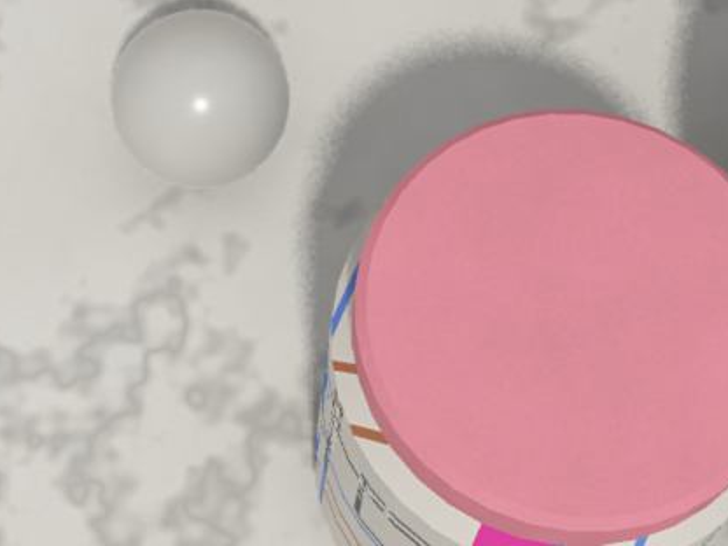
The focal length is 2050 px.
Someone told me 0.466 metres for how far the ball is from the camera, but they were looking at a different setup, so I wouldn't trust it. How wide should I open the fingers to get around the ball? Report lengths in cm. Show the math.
Distance ≈ 47.8 cm
Edge pixels: (137, 35), (263, 162)
Span in the image = √((263 - 137)² + (162 - 35)²) = 179 px
Actual span = distance × span in the image / focal length = 47.8 × 179 / 2050 = 4.2 cm
